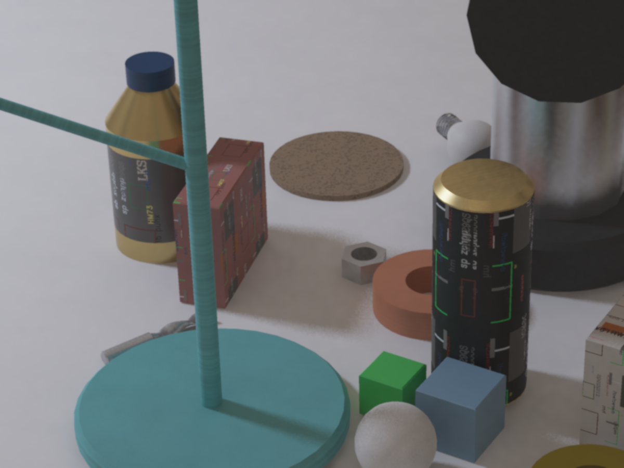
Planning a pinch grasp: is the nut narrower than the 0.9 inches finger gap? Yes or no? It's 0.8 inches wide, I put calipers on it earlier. Yes
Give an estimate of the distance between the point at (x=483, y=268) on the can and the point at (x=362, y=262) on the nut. Around 6 inches
